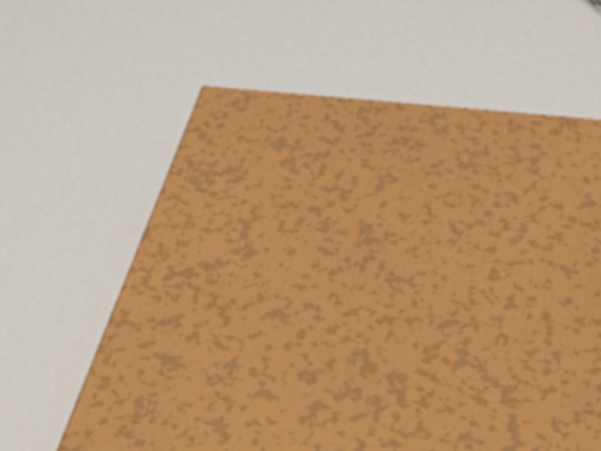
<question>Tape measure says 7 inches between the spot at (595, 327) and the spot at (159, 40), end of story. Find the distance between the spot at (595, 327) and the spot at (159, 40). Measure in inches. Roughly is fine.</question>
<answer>7 inches.</answer>
